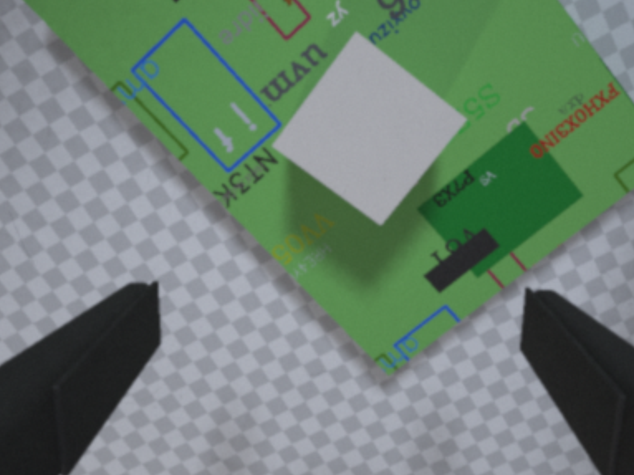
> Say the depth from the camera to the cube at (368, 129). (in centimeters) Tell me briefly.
The camera is 15.7 centimeters from the cube at (368, 129).
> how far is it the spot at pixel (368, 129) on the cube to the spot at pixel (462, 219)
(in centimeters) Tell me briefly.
~7.8 centimeters
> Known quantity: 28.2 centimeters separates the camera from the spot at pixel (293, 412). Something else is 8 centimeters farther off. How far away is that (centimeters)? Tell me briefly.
Going by the figure you gave, it's 36.2 centimeters.
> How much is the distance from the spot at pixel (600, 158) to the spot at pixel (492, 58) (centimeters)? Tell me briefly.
I get 6.3 centimeters.
